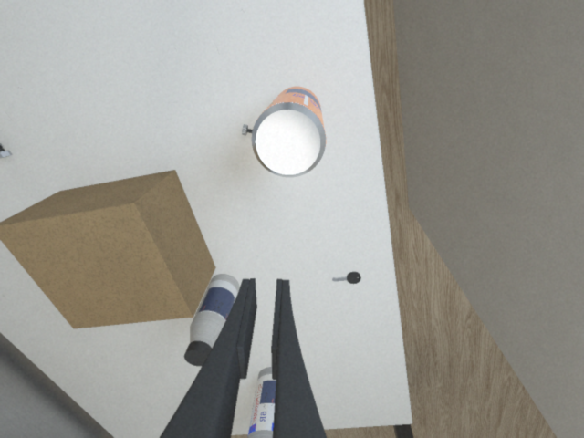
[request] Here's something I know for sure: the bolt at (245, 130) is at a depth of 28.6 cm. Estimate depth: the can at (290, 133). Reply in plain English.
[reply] That's 17.6 cm.
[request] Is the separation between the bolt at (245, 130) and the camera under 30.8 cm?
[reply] Yes.
